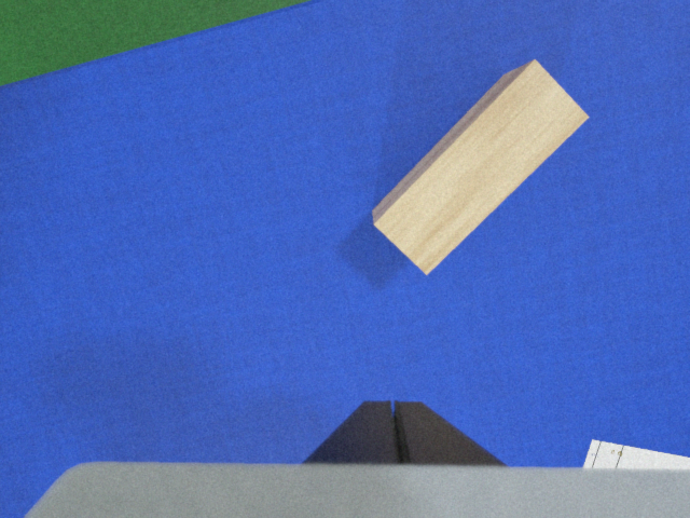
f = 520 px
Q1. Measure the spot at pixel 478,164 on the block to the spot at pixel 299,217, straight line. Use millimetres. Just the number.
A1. 82

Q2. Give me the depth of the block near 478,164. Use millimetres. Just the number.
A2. 181

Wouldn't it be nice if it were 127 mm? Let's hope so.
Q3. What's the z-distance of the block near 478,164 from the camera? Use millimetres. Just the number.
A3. 181

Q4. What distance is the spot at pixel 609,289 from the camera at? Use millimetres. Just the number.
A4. 229

